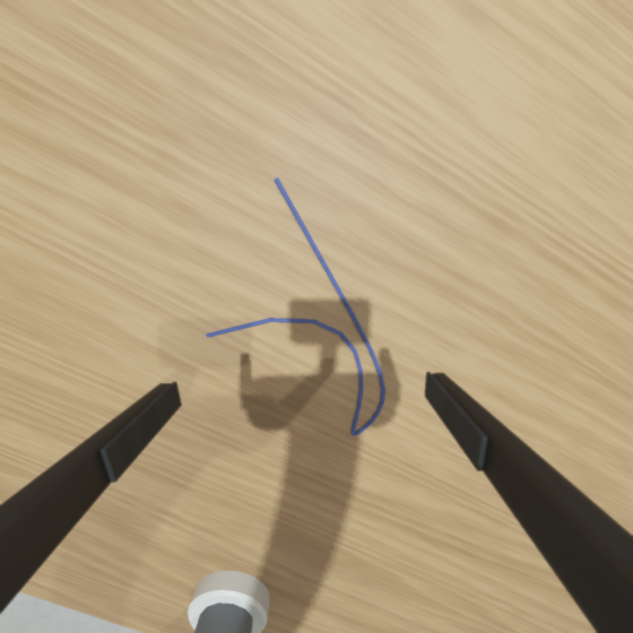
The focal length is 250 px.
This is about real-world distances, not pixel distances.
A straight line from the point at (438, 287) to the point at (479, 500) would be 23 cm long.
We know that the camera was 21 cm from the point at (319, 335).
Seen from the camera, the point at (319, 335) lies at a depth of 21 cm.
